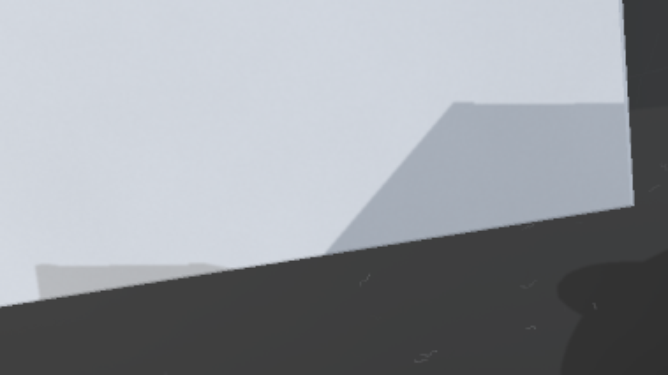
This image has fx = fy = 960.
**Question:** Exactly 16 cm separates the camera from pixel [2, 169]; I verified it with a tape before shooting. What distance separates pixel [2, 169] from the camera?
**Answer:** From what you told me, 16 cm.

